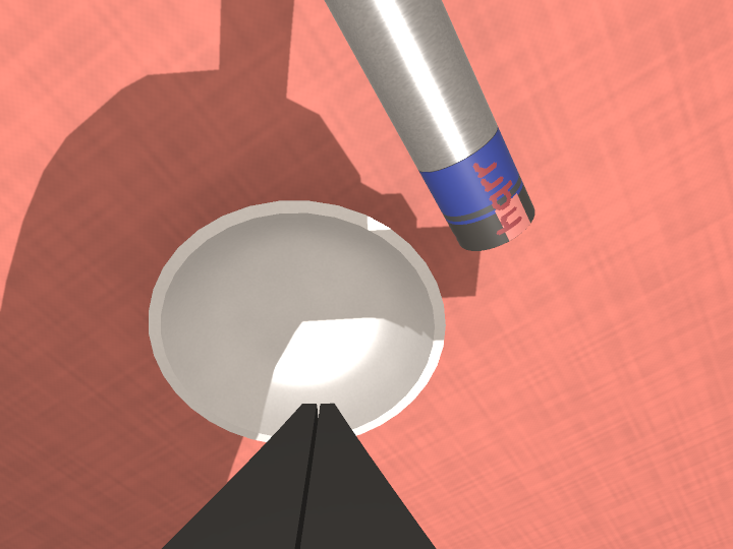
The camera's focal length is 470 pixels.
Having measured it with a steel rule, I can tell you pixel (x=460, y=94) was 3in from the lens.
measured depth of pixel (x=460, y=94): 3in
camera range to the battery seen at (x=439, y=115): 3in
